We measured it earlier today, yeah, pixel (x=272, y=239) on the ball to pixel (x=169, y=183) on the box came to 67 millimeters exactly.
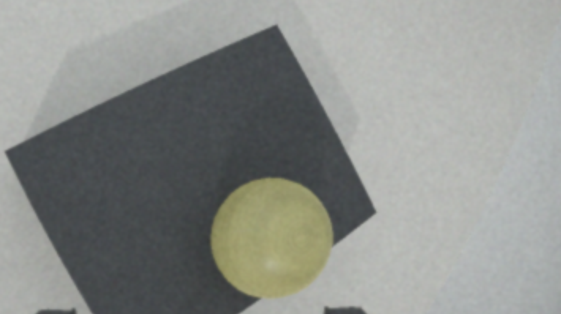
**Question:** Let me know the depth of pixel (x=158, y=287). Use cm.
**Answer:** 22.4 cm.

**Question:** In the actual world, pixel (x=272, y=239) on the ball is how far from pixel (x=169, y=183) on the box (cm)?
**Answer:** 6.7 cm.

